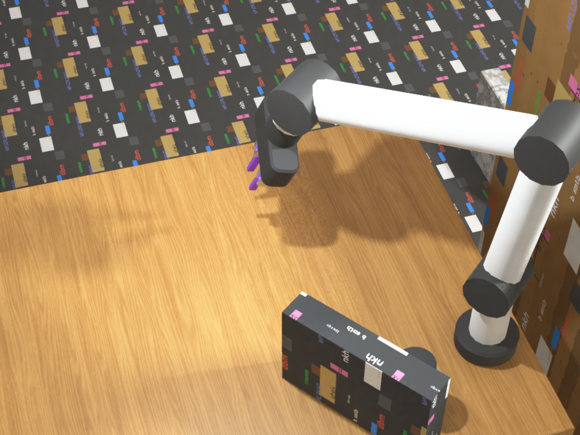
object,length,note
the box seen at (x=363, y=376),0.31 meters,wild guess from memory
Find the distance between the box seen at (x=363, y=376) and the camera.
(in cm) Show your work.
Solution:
True span ≈ 29.7 cm
Edge pixels: (282, 325), (441, 424)
Span in pixels = √((441 − 282)² + (424 − 325)²) = 187 px
Focal length ≈ 1140 px
Distance = focal length × true span ÷ span in pixels = 1140 × 29.7 ÷ 187 = 181.1 cm
